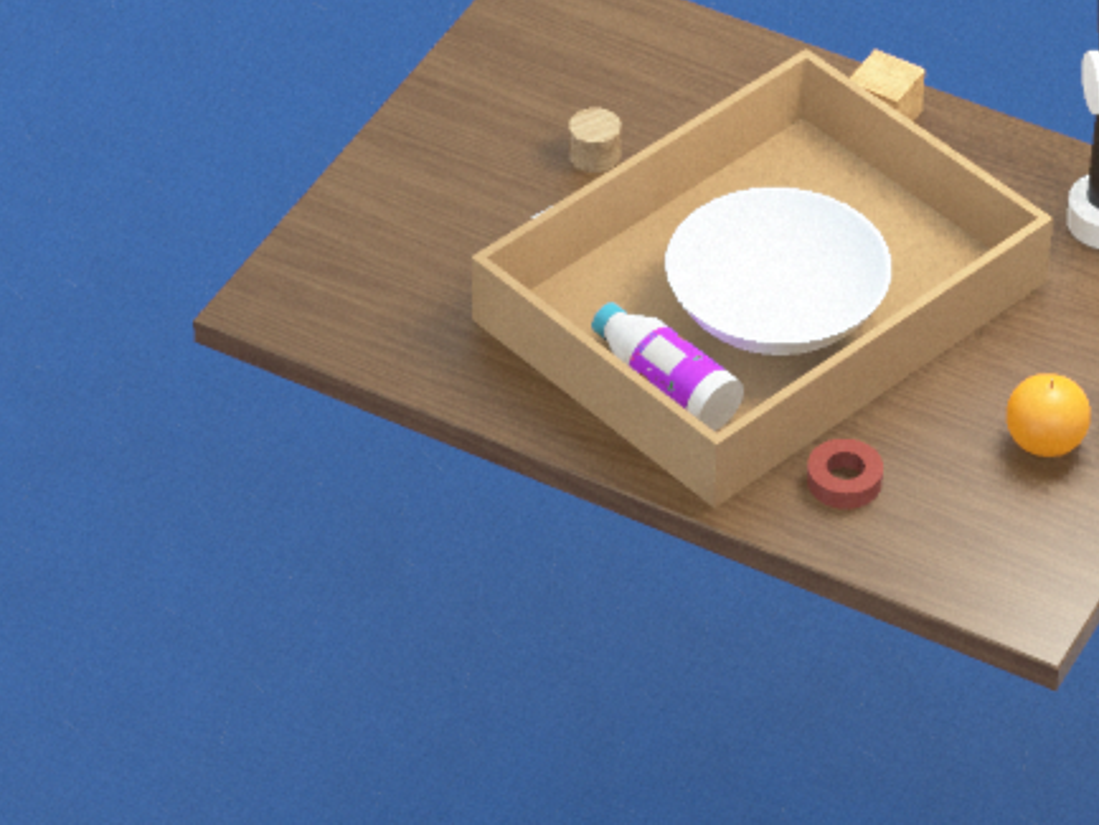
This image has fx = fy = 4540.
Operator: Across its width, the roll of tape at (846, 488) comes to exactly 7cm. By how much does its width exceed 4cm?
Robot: 3cm
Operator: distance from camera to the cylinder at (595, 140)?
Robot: 464cm
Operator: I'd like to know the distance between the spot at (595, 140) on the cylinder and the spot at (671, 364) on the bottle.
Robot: 35cm
